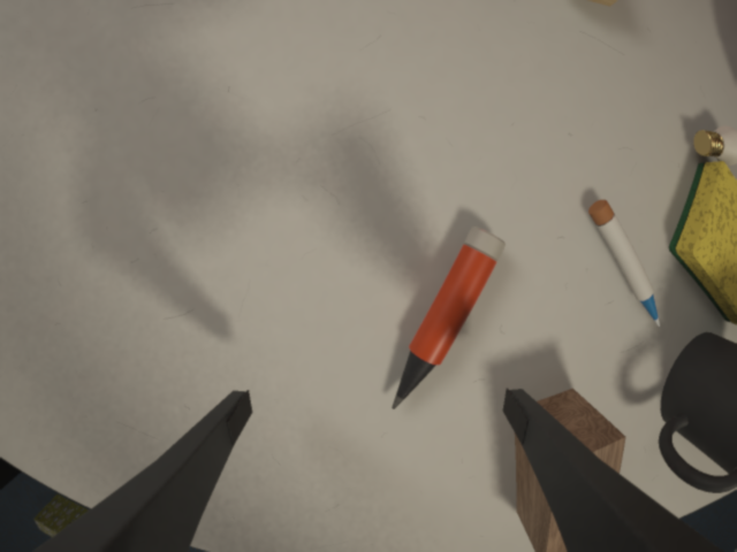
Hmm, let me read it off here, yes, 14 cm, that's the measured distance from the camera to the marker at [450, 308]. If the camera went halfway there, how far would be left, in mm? 70 mm.
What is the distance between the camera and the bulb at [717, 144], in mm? Approx. 122 mm.
